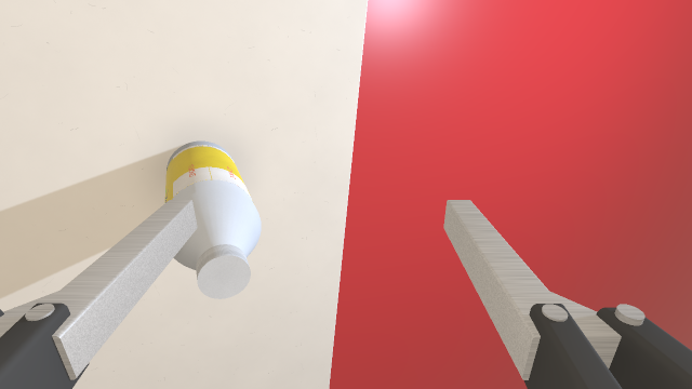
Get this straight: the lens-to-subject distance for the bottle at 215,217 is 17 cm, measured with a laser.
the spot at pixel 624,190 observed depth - 138.6 cm
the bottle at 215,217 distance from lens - 17 cm
